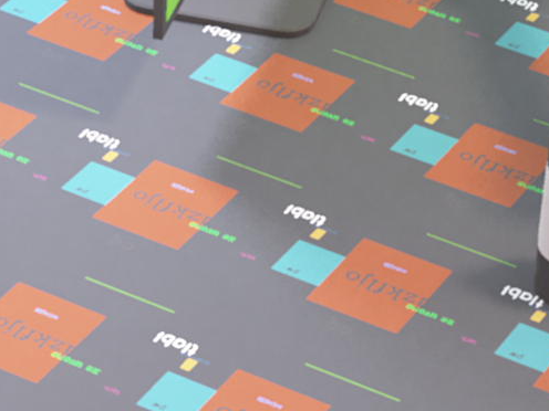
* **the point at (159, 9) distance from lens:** 2.26m.
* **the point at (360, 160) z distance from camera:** 2.31m.
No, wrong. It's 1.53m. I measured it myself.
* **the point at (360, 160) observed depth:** 1.53m.
